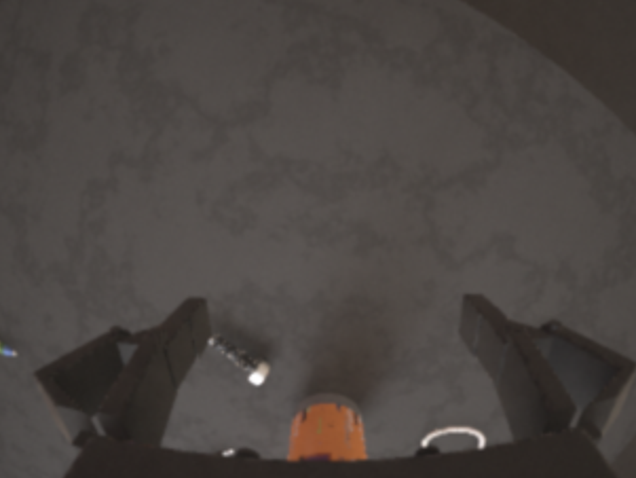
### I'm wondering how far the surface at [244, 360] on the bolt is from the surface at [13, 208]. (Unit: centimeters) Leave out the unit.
27

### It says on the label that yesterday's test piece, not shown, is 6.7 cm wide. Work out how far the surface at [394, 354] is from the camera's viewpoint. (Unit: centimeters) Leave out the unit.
28.8

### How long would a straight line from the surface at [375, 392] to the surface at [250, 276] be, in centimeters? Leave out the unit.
15

